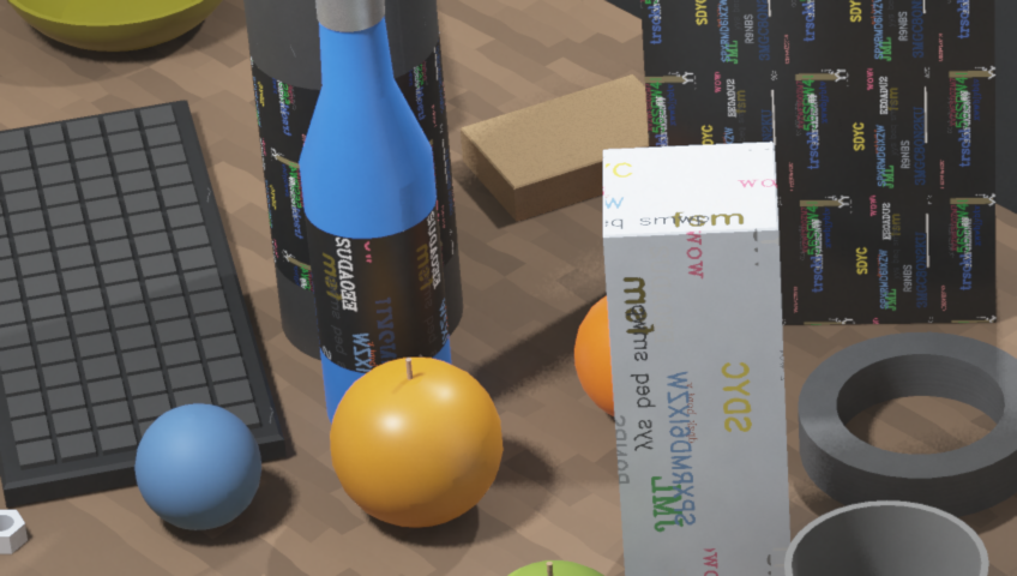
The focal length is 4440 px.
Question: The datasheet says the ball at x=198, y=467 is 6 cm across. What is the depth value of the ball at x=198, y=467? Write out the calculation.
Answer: Physical size ~ 6.0 cm (from the question)
Edges: (143, 439), (254, 494)
Size in pixels = sqrt((254 - 143)**2 + (494 - 439)**2) = 124 px
Depth = focal length * physical size / size in pixels = 4440 * 6.0 / 124 = 214.8 cm
